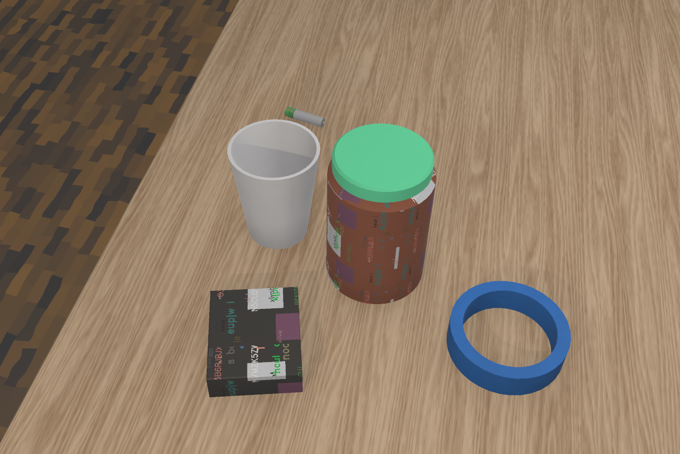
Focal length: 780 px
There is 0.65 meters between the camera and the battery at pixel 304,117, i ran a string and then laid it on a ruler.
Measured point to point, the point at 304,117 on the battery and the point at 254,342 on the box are 0.238 meters apart.
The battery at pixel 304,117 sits 0.65 meters from the camera.
